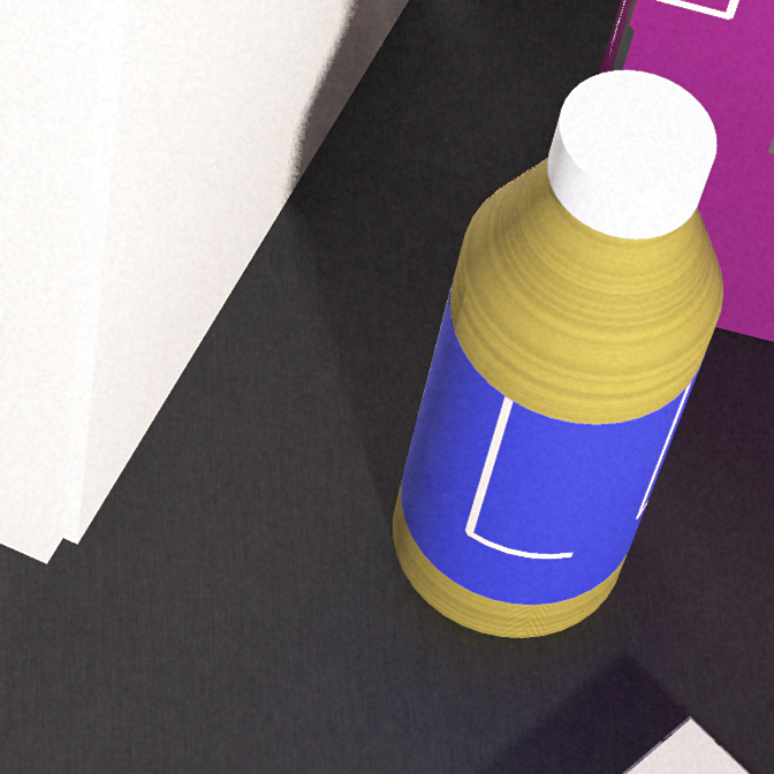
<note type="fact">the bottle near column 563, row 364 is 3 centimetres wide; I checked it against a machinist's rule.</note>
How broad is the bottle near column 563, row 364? 3 centimetres
